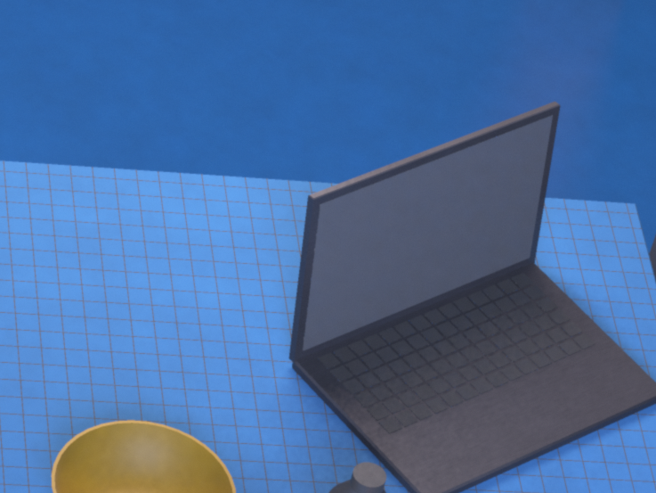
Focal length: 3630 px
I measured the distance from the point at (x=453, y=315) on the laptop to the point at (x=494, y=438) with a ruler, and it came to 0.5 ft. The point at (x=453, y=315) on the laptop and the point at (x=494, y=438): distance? 0.5 ft.
